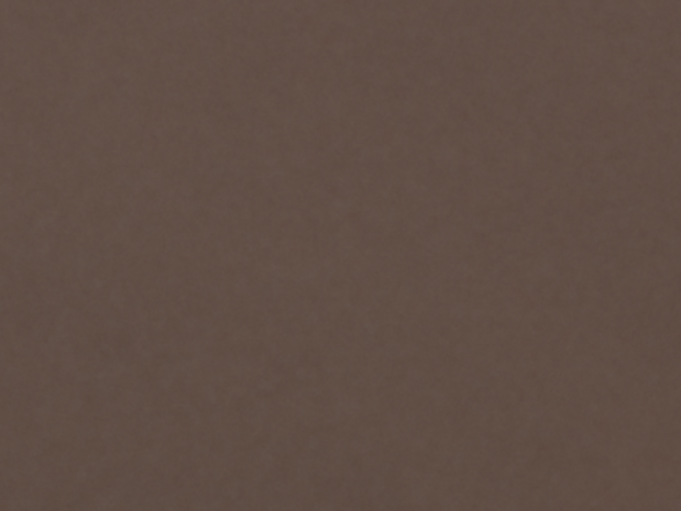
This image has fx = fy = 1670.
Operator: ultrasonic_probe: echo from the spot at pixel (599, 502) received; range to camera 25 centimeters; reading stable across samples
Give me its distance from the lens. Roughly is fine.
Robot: 25 centimeters
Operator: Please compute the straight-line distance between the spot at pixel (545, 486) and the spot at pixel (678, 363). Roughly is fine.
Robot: around 3 centimeters
